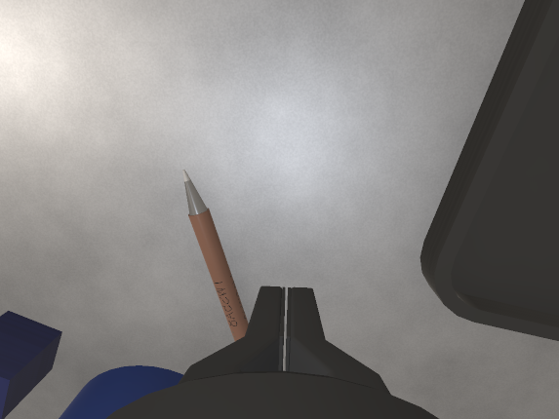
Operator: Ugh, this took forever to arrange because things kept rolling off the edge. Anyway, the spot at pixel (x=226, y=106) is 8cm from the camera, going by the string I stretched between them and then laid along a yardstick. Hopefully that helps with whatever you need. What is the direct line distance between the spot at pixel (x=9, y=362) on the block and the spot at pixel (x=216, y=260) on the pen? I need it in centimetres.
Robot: 7.6 cm
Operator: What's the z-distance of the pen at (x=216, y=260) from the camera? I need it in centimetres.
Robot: 8.9 cm
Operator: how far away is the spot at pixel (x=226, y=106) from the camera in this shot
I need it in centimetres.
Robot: 8 cm
